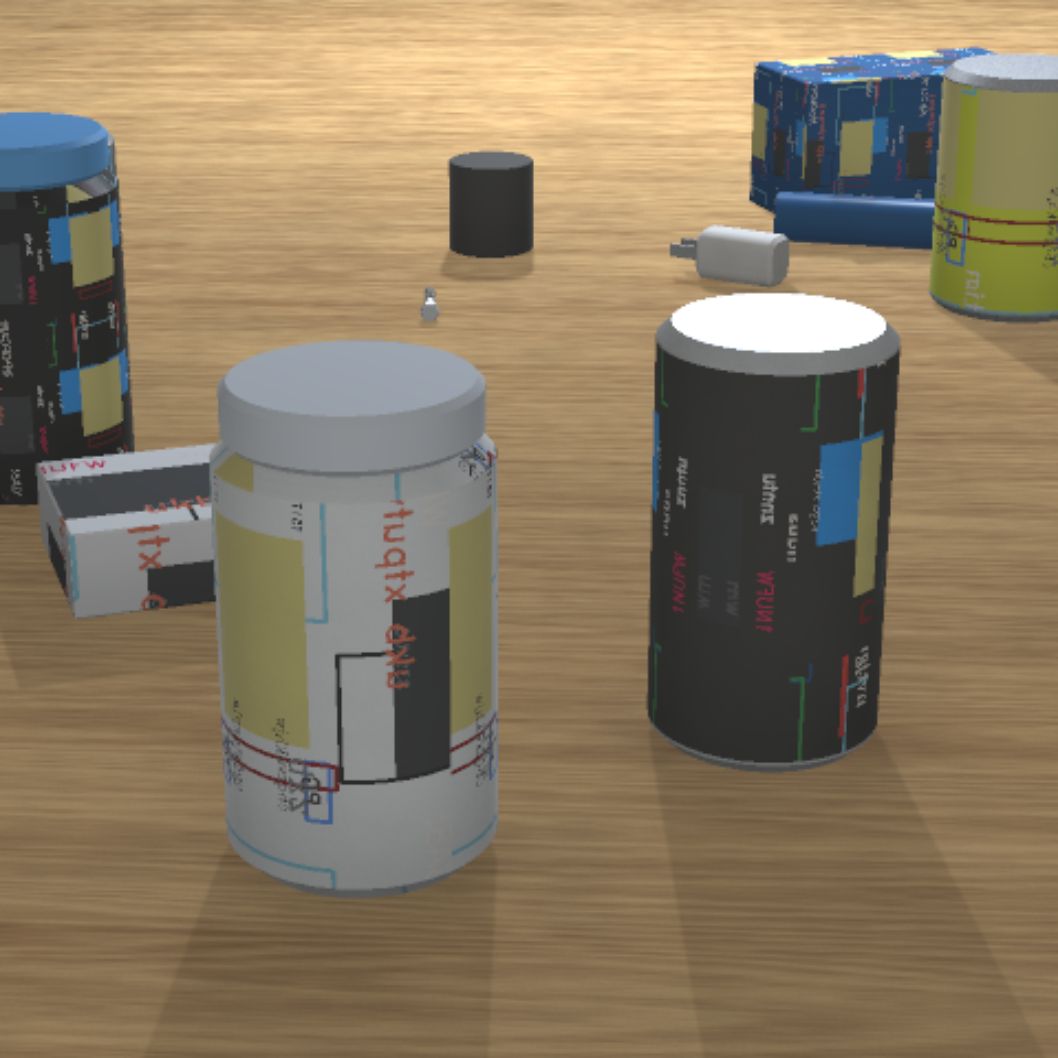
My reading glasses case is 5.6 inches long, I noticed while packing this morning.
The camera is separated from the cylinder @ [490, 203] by 46 inches.
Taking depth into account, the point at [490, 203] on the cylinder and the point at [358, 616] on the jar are 25 inches apart.
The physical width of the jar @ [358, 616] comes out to 3 inches.
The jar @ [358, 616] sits 22 inches from the camera.
